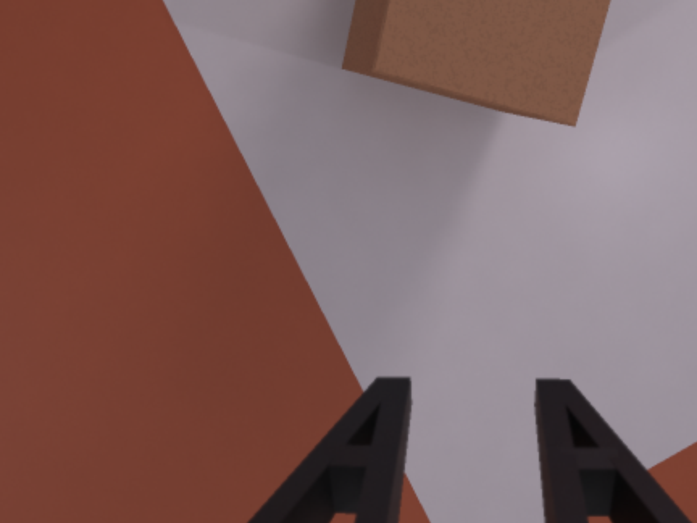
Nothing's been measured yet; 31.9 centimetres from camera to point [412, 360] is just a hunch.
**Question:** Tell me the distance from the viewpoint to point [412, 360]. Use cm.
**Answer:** ~33.1 centimetres

